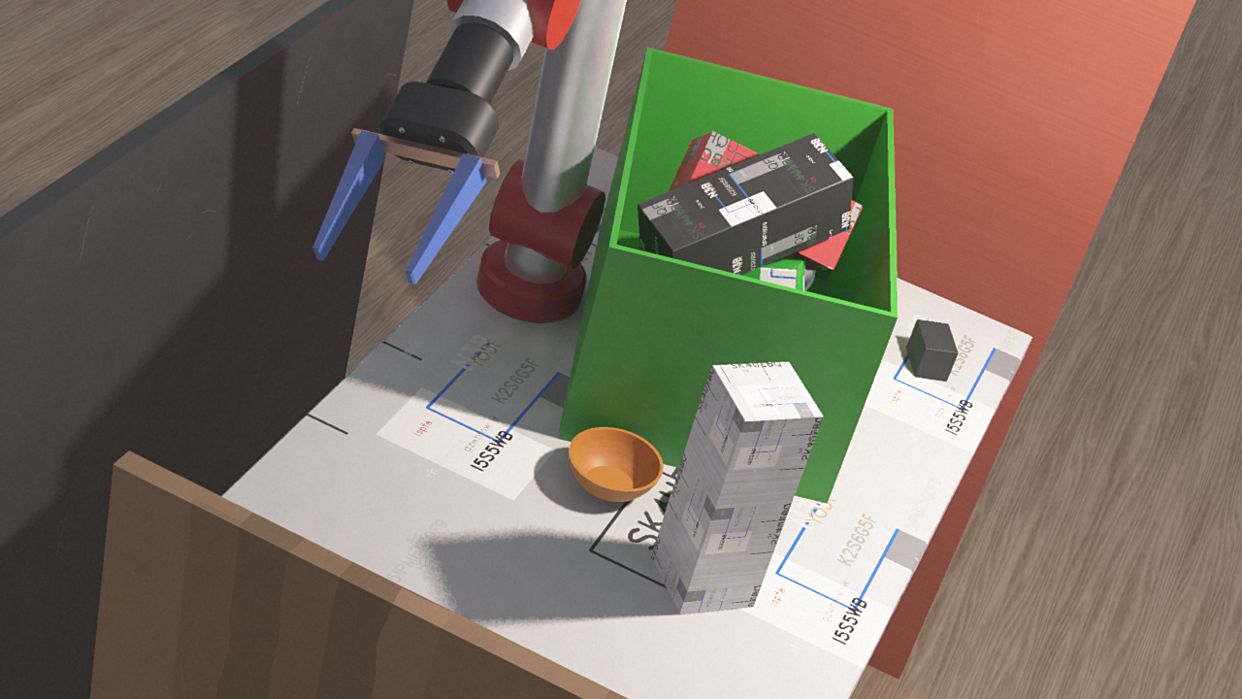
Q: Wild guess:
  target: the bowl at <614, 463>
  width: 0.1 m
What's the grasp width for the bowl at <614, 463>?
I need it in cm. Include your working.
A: Distance from the camera ≈ 184.1 cm
Endpoints: (571, 464), (663, 464)
Apparent size = 663 − 571 = 92 px
Focal length ≈ 2020 px
True size = distance from the camera × apparent size / focal length = 184.1 × 92 / 2020 = 8.4 cm
